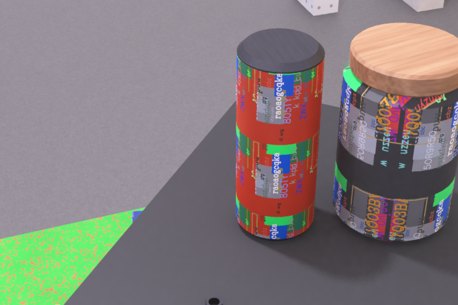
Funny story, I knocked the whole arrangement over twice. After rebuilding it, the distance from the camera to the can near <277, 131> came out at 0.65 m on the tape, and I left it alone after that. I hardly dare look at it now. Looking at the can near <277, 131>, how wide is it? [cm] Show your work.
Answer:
Distance from the camera = 65.0 cm, as given
Edge pixels: (236, 134), (318, 135)
Span in the image = √((318 − 236)² + (135 − 134)²) = 82 px
Focal length ≈ 850 px
Real span = distance from the camera × span in the image ÷ focal length = 65.0 × 82 ÷ 850 = 6.3 cm
